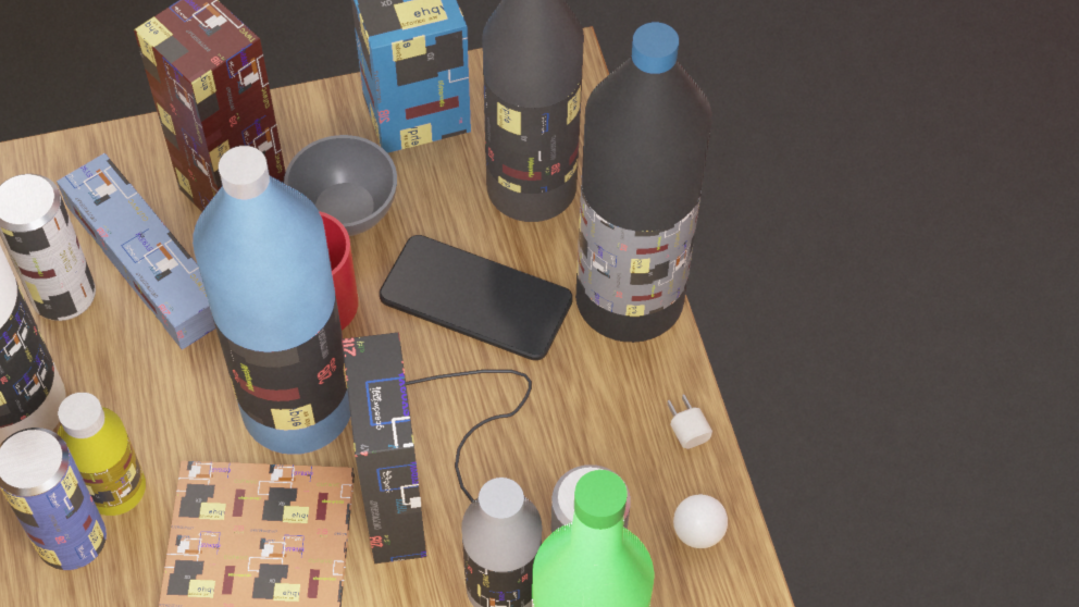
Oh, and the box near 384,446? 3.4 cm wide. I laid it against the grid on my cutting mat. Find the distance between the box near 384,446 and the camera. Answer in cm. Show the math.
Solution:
True span = 3.4 cm (as stated)
Edge pixels: (354, 452), (414, 444)
Apparent span = √((414 - 354)² + (452 - 444)²) = 61 px
Focal length ≈ 1770 px
Distance from the camera = focal length · true span / apparent span = 1770 · 3.4 / 61 = 98.7 cm
